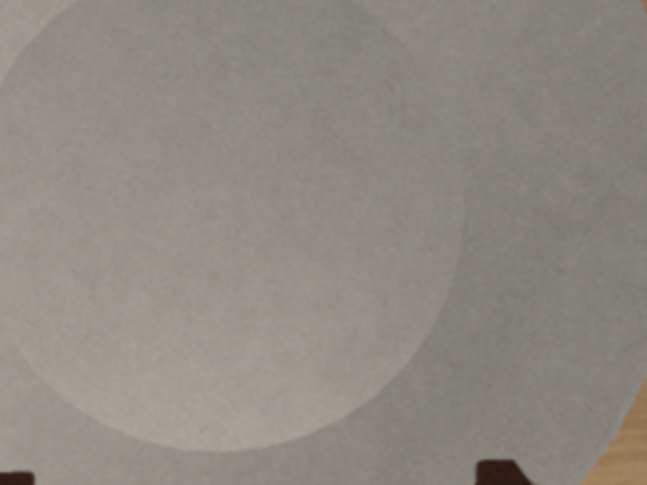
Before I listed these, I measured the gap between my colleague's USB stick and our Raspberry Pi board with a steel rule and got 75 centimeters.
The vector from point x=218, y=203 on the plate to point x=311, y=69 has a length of 5 centimeters.
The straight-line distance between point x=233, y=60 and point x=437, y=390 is 11 centimeters.
